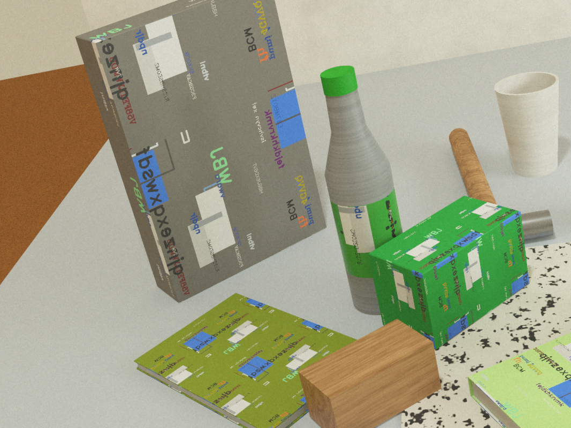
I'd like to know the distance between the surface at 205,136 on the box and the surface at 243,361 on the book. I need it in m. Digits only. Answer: 0.242
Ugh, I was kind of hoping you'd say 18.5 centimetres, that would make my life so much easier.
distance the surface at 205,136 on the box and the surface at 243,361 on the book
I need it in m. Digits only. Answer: 0.242
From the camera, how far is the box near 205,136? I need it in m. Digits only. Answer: 0.922
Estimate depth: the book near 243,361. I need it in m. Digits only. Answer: 0.816
